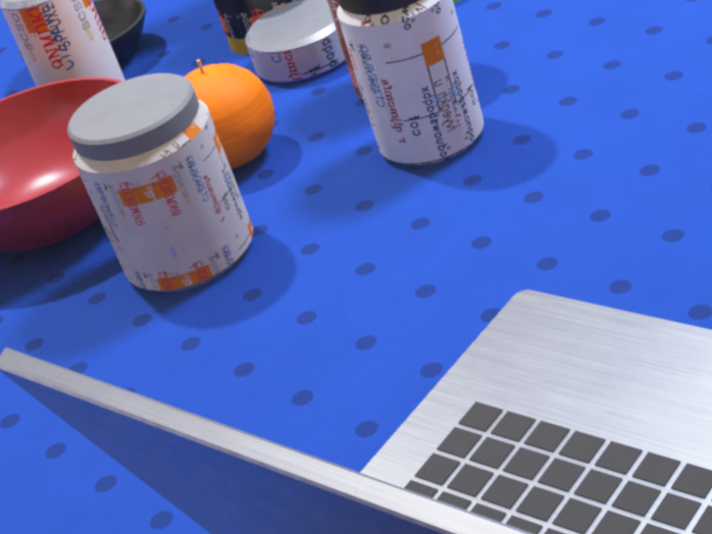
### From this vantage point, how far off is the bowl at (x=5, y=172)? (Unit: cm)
101.2 cm.

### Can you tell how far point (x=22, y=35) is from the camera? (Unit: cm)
101.7 cm.

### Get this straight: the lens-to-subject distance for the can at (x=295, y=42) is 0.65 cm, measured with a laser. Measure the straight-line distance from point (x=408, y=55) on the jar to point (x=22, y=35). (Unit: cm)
34.1 cm.

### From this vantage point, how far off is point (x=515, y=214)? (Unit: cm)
81.4 cm.

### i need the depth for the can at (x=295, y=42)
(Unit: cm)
That 0.65 cm doesn't fit this picture. I'd estimate 102.2 cm.

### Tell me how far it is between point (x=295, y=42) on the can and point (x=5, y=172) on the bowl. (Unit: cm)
24 cm.

